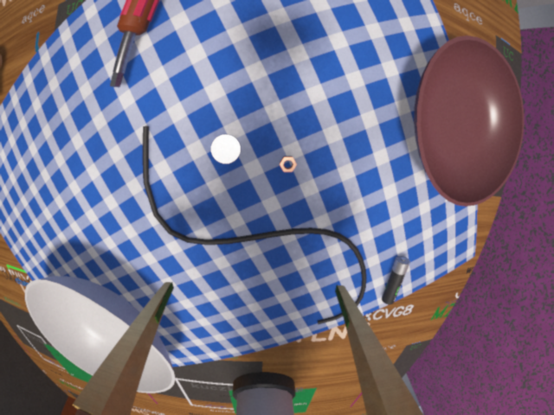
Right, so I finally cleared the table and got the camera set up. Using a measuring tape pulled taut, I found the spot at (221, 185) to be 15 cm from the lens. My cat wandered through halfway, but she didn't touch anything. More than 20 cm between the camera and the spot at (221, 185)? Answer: no
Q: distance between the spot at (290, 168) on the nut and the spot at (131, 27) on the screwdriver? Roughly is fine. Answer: around 13 cm
